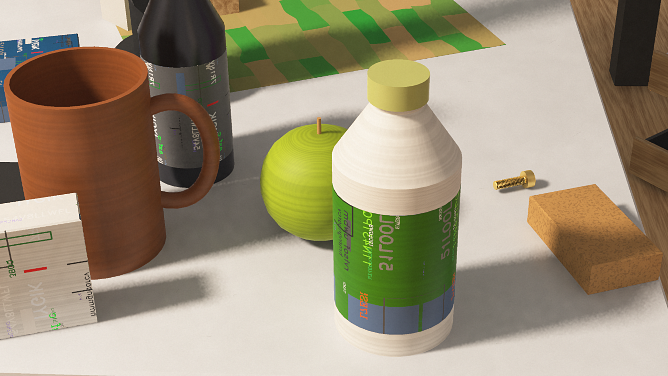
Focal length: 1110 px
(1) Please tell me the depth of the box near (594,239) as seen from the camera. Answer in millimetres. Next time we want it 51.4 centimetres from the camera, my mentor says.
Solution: ~633 mm
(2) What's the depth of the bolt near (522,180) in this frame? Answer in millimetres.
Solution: ~713 mm
